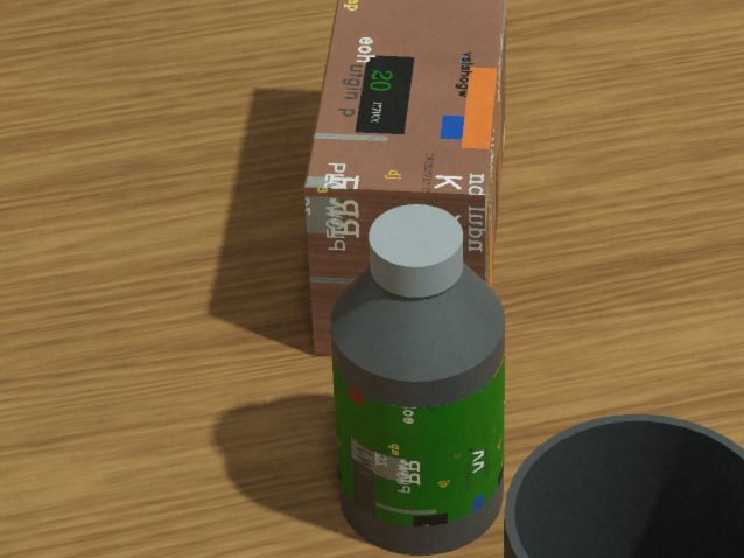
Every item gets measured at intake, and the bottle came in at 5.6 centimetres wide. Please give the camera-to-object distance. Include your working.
True size ≈ 5.6 cm (as stated)
Edge pixels: (334, 379), (504, 379)
Apparent size = 504 - 334 = 170 px
Focal length ≈ 2560 px
Distance from the camera = focal length × true size / apparent size = 2560 × 5.6 / 170 = 84.3 cm
